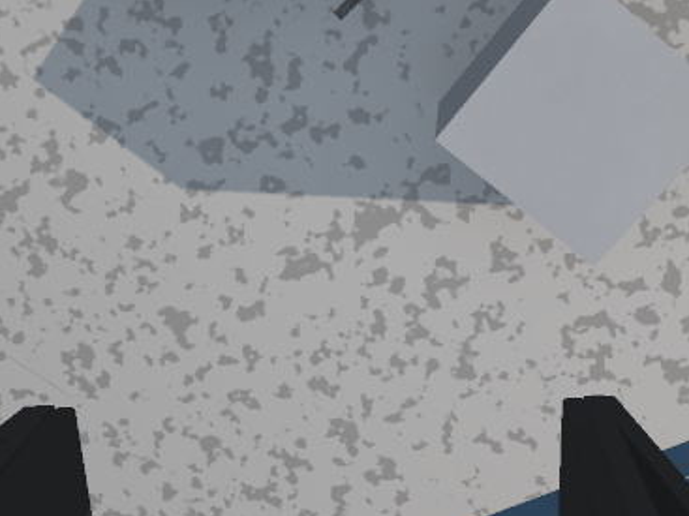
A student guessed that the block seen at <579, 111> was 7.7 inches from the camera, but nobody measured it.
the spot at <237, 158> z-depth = 9.5 inches
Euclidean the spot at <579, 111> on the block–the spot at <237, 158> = 3.8 inches
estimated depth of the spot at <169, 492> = 11.1 inches
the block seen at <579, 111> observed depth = 7.2 inches
